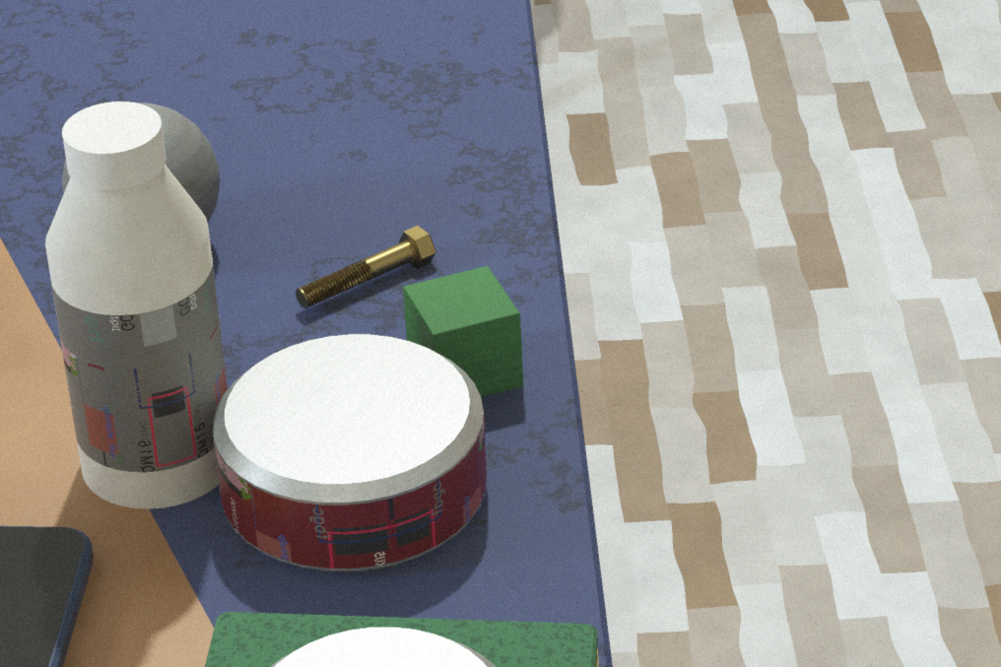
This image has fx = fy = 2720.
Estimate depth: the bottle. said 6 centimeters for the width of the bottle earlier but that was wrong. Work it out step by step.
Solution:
Physical span ≈ 5.0 cm
Opposite edges: (56, 317), (216, 293)
Span in the image = √((216 - 56)² + (317 - 293)²) = 162 px
Depth = focal length · physical span / span in the image = 2720 · 5.0 / 162 = 84.0 cm
